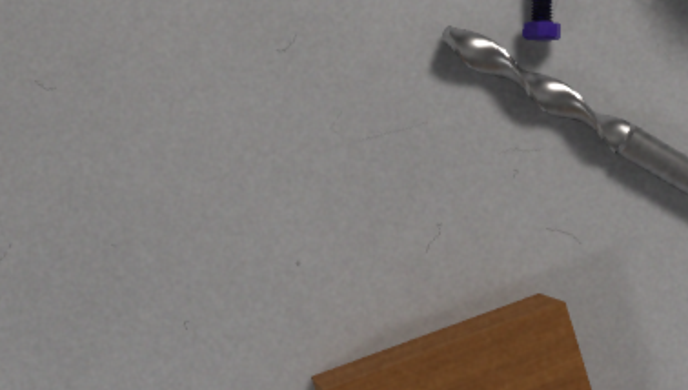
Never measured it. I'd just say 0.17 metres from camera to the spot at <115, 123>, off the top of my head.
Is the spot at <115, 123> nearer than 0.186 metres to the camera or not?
no
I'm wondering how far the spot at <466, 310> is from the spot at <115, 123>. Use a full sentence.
The vector from the spot at <115, 123> to the spot at <466, 310> has a length of 0.07 metres.
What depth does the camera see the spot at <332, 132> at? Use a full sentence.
Relative to the camera, the spot at <332, 132> sits at a depth of 0.236 metres.
